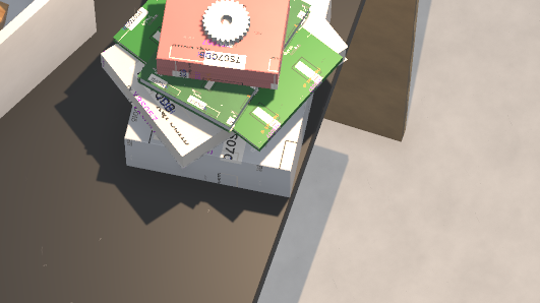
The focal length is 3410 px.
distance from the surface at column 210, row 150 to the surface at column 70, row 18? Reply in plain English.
Straight line: 0.22m.

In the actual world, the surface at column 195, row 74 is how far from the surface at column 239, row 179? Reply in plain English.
Roughly 0.15m in a straight line.

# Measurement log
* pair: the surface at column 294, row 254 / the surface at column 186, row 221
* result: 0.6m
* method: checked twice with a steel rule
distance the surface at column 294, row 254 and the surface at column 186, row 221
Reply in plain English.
0.6m, going by the figure you gave.

